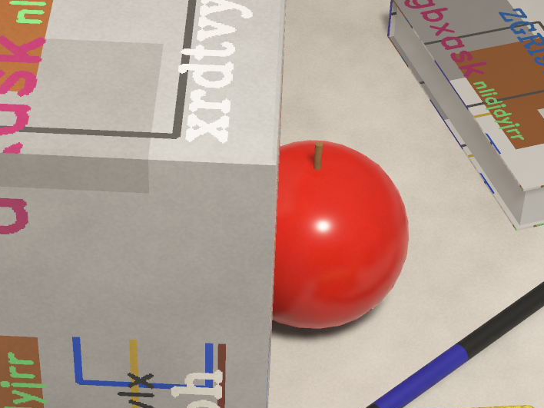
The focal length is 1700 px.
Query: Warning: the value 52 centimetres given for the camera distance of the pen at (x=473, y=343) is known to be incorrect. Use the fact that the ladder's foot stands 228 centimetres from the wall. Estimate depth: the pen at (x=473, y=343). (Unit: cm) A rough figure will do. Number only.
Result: 57
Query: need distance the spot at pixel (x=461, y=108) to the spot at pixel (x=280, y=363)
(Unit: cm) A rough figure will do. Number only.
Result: 14
